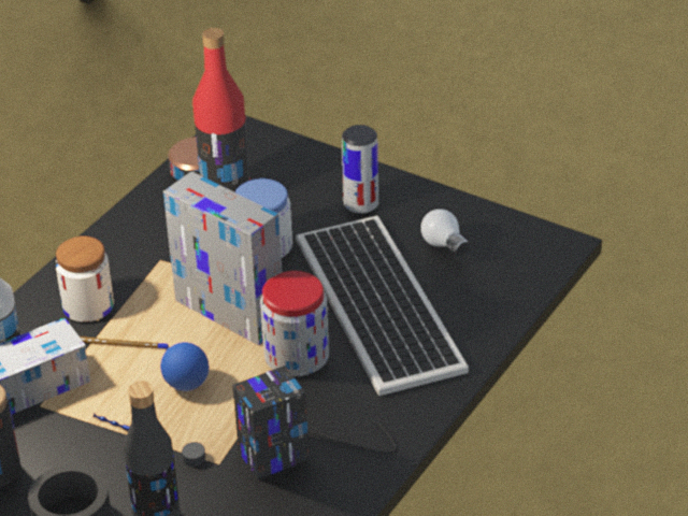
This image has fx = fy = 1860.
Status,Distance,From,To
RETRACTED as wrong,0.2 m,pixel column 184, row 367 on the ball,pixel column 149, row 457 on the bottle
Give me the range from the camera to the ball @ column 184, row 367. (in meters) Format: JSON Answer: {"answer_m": 2.49}
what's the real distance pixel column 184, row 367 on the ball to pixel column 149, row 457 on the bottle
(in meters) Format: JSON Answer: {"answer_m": 0.27}
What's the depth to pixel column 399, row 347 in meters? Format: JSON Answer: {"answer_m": 2.57}
